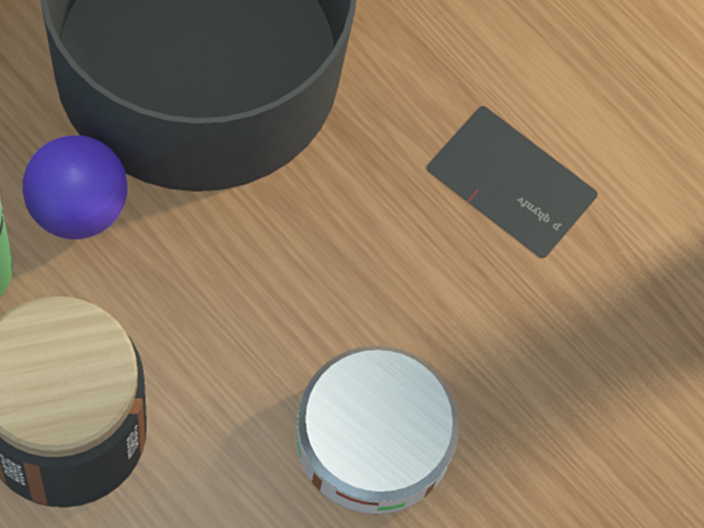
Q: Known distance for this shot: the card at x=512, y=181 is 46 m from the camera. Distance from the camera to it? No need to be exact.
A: 46 m can't be right. It looks like about 46 inches.
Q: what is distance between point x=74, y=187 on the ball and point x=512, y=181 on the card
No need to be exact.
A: 10 inches
